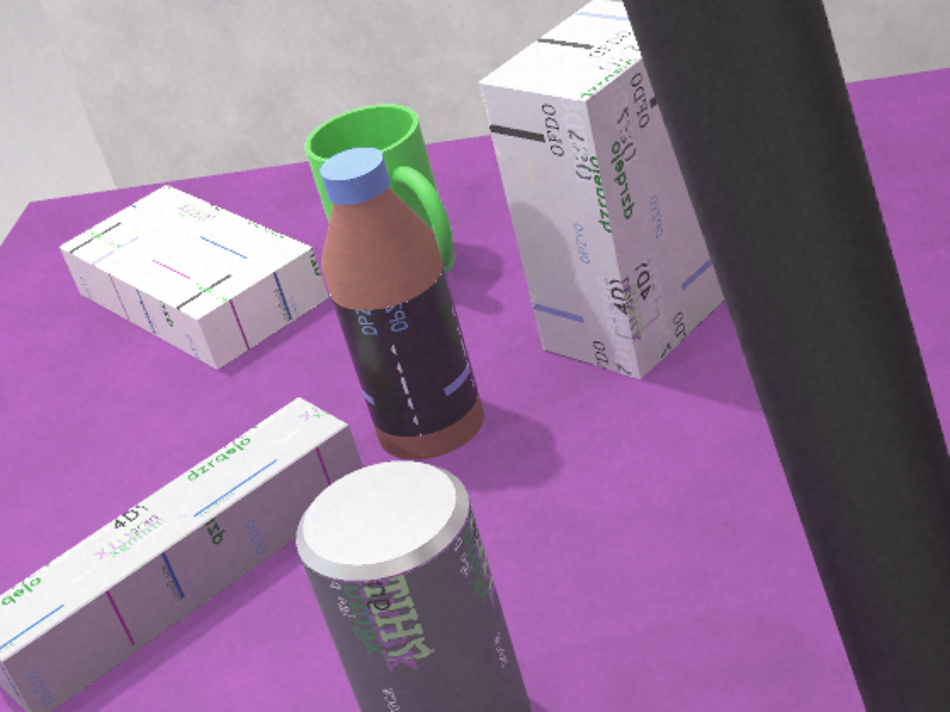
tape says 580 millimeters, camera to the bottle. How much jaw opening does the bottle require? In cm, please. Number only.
4.2
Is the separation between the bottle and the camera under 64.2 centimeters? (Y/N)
Y
